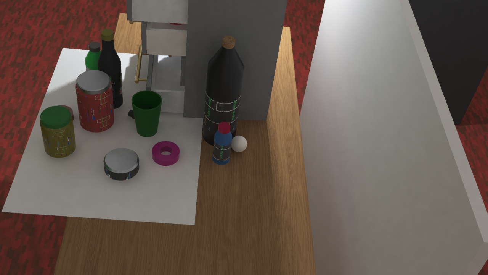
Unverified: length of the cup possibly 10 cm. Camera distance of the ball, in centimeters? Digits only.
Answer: 156
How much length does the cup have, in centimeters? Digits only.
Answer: 12
